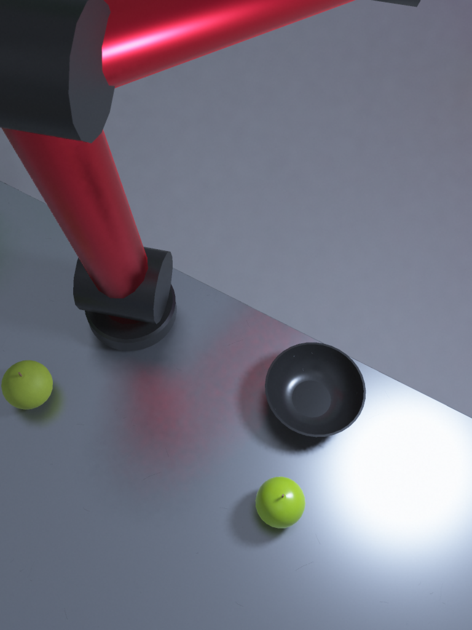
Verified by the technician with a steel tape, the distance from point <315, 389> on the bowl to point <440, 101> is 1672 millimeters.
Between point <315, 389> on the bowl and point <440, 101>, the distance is 1672 millimeters.
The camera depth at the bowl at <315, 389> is 908 millimeters.
